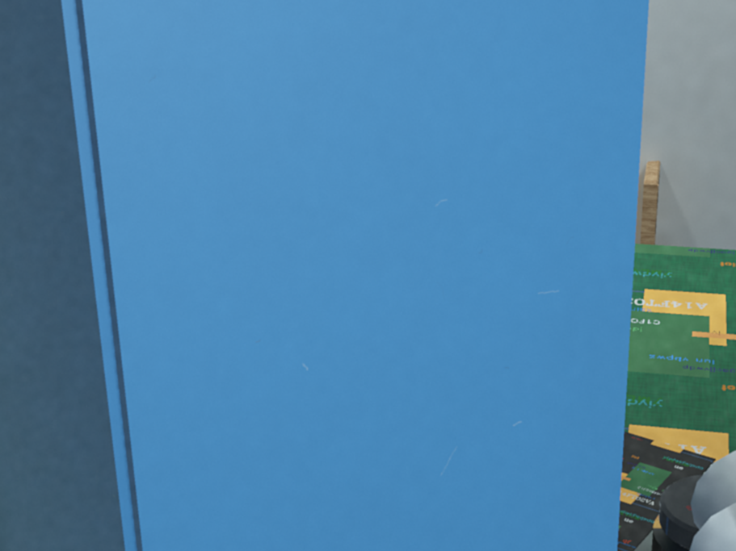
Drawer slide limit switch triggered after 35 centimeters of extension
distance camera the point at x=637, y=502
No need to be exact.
approx. 86 centimeters
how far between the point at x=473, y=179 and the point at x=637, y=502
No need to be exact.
approx. 51 centimeters
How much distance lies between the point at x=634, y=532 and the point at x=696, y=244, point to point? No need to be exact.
approx. 267 centimeters
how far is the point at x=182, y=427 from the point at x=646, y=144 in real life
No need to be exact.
approx. 301 centimeters
